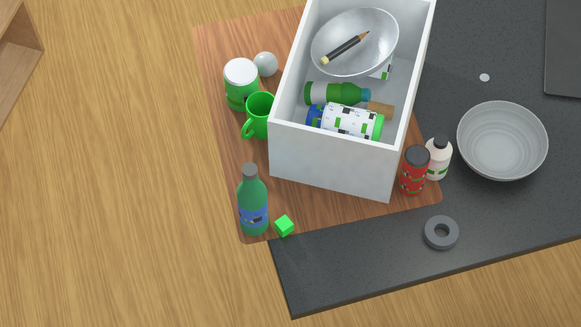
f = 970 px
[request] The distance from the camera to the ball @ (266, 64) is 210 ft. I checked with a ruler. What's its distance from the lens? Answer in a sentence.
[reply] About 7.1 ft, going by the photo. Is 210 ft a typo?
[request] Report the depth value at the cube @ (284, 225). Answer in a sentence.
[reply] The depth is 6.5 ft.
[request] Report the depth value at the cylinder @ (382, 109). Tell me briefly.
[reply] Estimated at 6.9 ft.
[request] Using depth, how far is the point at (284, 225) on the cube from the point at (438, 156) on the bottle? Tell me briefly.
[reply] Close to 1.1 ft.
